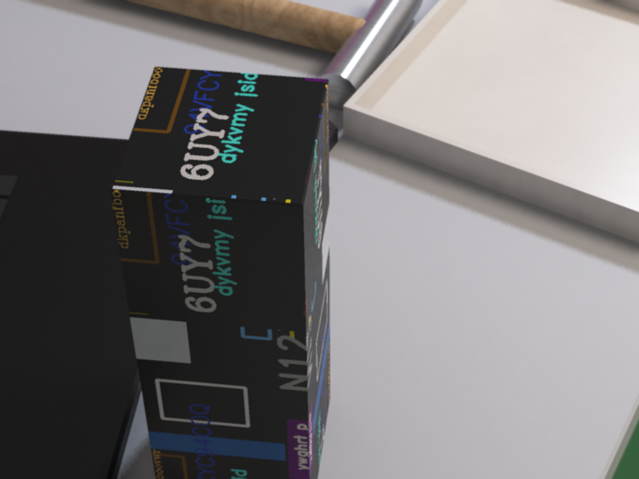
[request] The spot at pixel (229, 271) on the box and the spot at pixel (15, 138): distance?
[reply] The segment joining the spot at pixel (229, 271) on the box and the spot at pixel (15, 138) has a length of 32 centimeters.
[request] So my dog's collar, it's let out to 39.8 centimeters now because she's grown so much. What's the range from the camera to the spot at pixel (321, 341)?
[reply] The camera depth at the spot at pixel (321, 341) is 56.4 centimeters.
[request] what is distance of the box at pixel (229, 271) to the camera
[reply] The range from the camera to the box at pixel (229, 271) is 48.1 centimeters.
